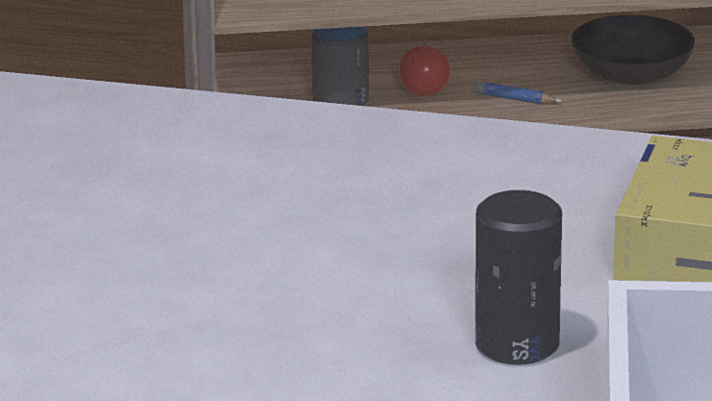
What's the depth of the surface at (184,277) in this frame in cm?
260

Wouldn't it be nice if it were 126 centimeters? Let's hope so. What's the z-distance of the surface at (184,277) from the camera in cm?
260

